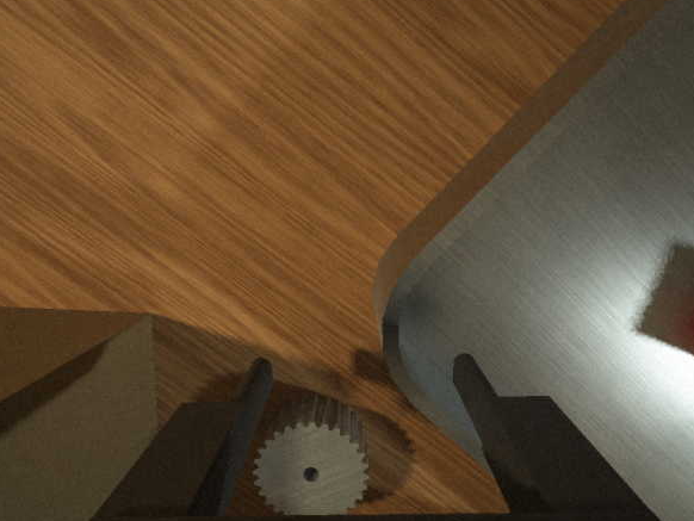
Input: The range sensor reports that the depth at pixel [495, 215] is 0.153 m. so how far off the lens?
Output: It's 0.153 m away.
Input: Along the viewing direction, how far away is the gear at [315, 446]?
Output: That's 0.152 m.
